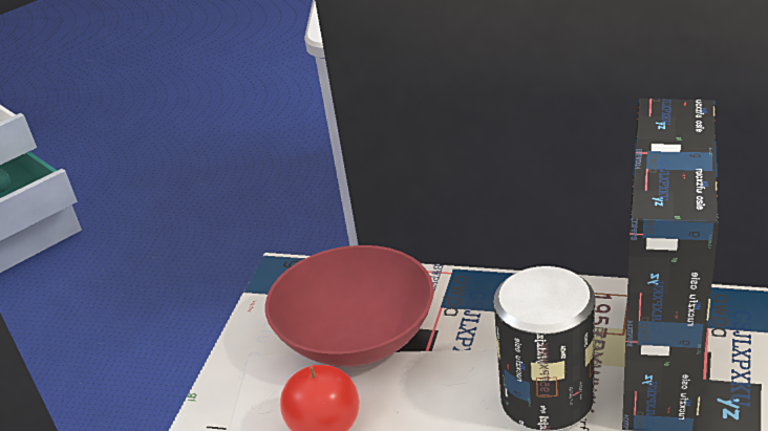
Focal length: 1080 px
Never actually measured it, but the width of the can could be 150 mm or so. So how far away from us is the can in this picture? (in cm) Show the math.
True span ≈ 7.1 cm
Opposite edges: (497, 348), (594, 348)
Apparent span = 594 - 497 = 97 px
Depth = focal length × true span / apparent span = 1080 × 7.1 / 97 = 79.1 cm
